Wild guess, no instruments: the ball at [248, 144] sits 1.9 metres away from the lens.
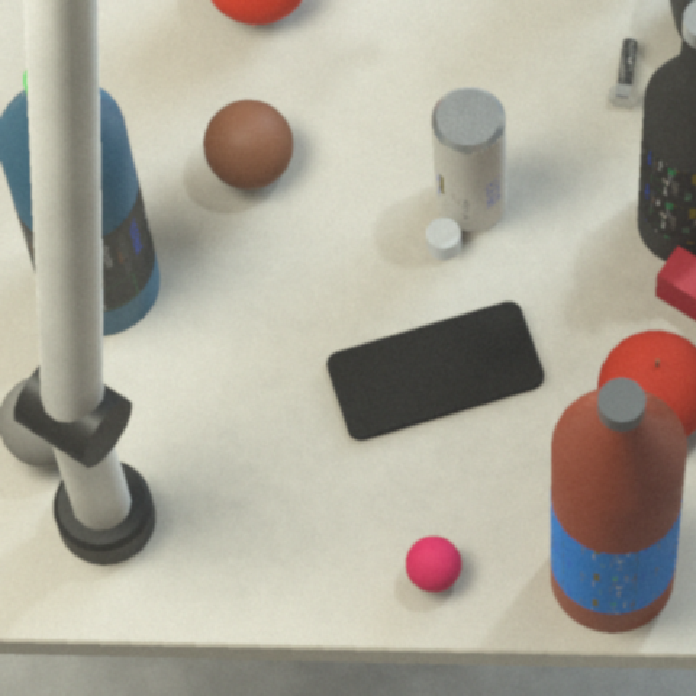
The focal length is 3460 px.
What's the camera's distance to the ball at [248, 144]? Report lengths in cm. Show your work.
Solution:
Real span ≈ 6.5 cm
Edge pixels: (216, 176), (279, 113)
Apparent span = √((279 - 216)² + (176 - 113)²) = 89 px
Distance = focal length · real span / apparent span = 3460 · 6.5 / 89 = 252.7 cm
